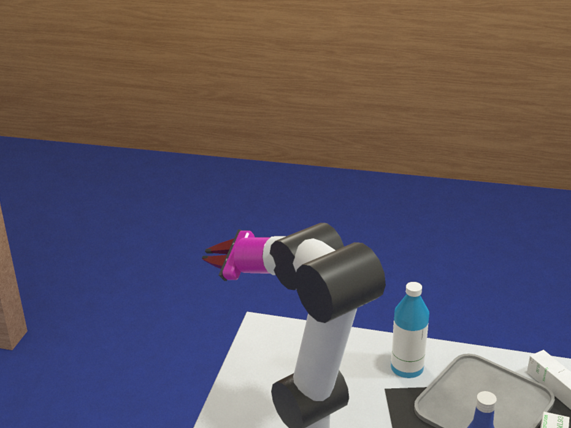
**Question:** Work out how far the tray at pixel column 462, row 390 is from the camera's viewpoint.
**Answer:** 167 centimetres

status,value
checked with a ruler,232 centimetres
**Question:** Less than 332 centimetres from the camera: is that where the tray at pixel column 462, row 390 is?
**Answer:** yes

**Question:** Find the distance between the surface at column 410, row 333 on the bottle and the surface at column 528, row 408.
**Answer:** 37 centimetres

